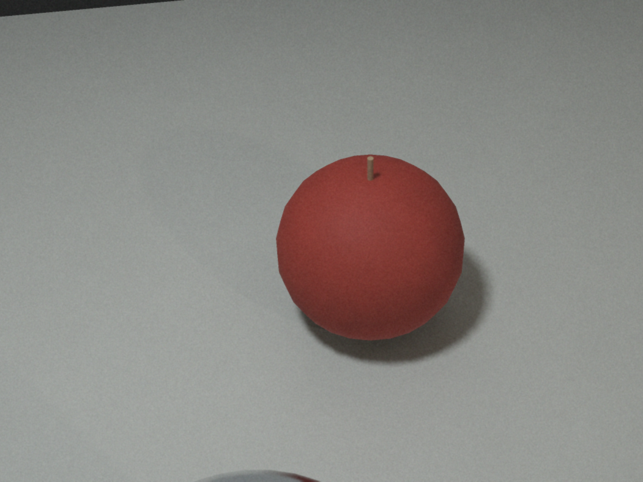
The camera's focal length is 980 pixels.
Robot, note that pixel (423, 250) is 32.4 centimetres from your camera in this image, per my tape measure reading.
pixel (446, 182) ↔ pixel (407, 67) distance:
9.7 centimetres
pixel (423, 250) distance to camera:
32.4 centimetres
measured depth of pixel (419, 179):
33.8 centimetres
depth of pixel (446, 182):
43.1 centimetres
